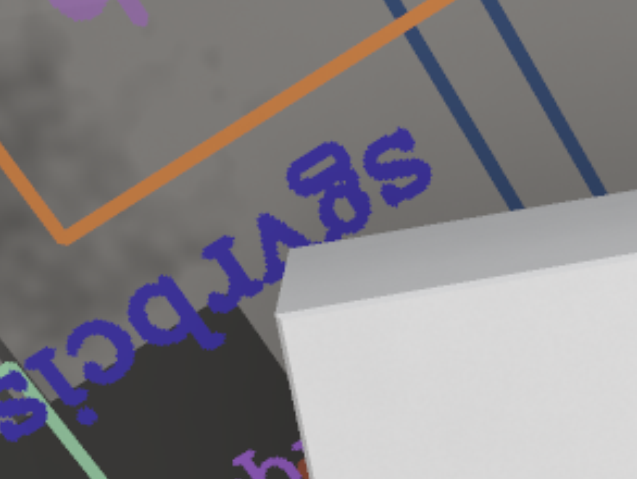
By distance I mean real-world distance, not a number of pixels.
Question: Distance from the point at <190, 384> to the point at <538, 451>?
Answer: 0.073 metres

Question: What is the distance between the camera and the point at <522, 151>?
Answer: 0.205 metres

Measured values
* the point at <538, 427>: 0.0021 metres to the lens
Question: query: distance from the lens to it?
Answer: It looks closer to 0.173 metres, so I'd double-check that 0.0021 metres.

